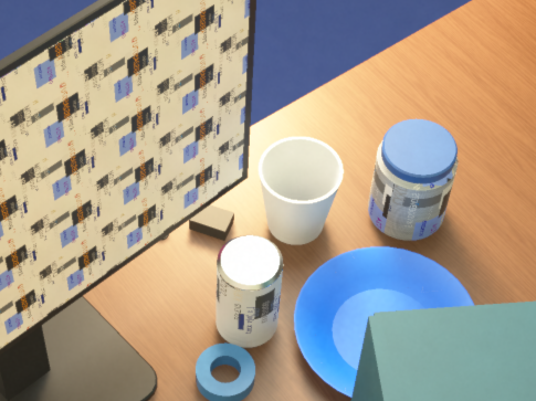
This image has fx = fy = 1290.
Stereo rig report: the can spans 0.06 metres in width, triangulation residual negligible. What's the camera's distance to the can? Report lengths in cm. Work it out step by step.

Actual size ~ 6.0 cm (your figure)
Endpoints: (217, 290), (280, 292)
Size in the image = sqrt((280 - 217)**2 + (292 - 290)**2) = 63 px
Depth = focal length * actual size / size in the image = 1290 * 6.0 / 63 = 122.9 cm
